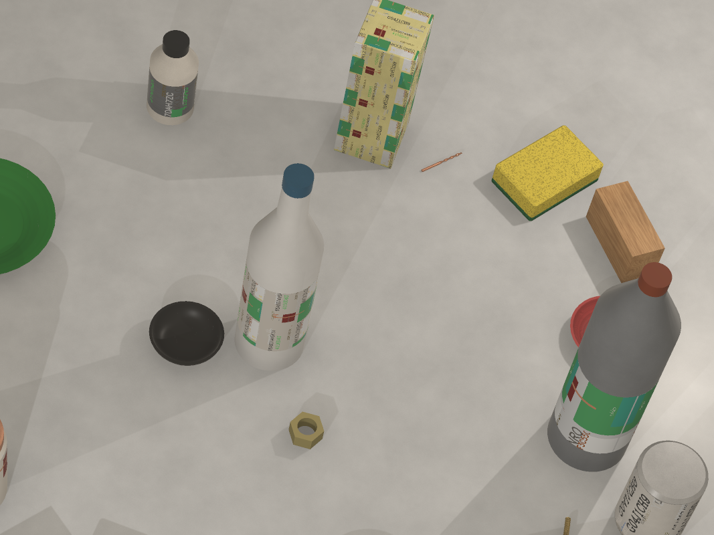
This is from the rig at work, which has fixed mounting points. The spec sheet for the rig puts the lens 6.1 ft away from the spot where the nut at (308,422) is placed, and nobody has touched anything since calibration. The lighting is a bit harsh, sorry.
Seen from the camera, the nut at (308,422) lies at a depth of 6.1 ft.
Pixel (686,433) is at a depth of 6.3 ft.
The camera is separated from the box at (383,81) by 6.4 ft.
